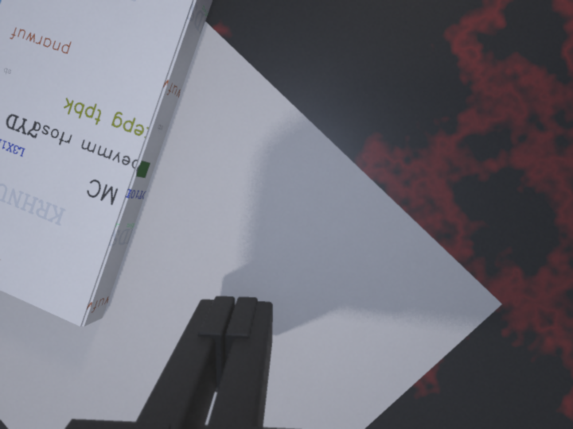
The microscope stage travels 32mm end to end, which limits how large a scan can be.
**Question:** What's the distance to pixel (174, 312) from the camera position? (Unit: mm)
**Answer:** ~160mm.

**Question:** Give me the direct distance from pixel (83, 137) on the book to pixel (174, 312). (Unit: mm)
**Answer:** ~85mm.

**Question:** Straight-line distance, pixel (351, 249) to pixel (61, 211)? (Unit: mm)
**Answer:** ~125mm.

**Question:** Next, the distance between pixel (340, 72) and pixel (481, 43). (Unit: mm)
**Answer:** ~57mm.

